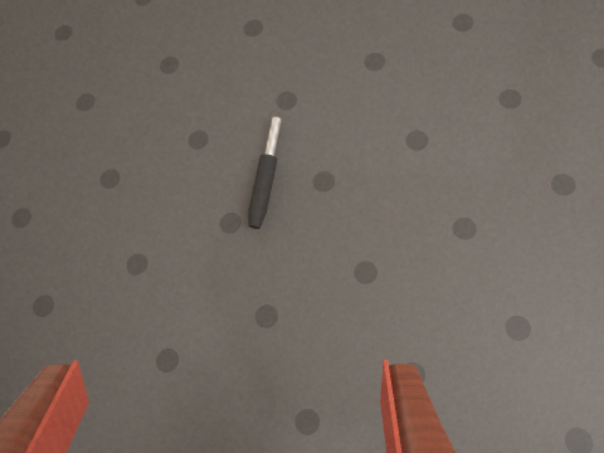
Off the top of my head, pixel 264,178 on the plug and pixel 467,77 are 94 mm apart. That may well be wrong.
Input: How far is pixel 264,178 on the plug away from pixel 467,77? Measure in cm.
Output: 9.3 cm.
